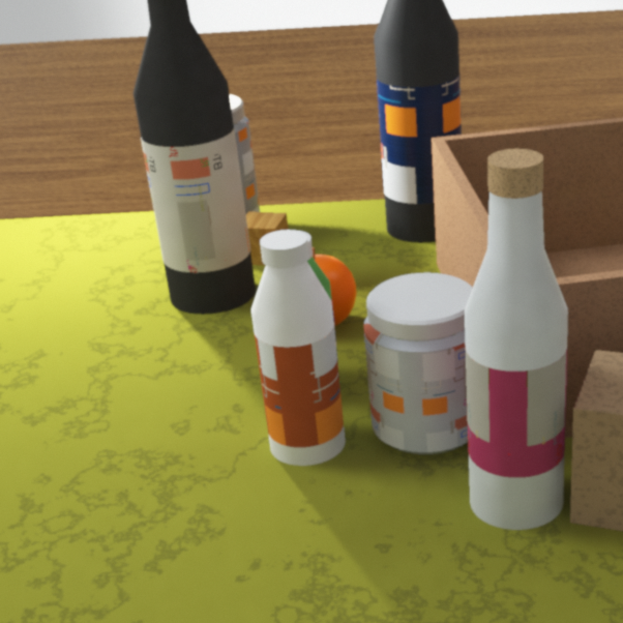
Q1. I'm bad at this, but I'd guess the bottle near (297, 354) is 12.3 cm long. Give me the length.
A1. approximately 16.2 cm

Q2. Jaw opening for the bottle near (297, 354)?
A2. approximately 5.1 cm

